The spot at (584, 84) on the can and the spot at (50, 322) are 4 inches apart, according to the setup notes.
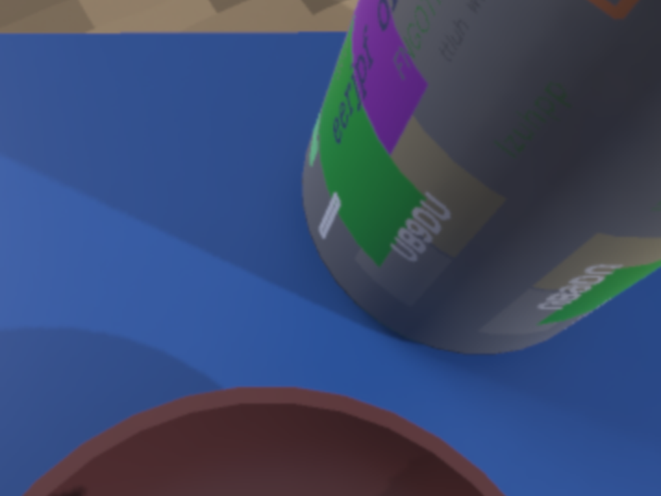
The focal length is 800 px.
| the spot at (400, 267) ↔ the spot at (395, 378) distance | 1 inch. |
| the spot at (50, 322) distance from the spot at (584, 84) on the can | 4 inches. |
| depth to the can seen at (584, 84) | 3 inches. |
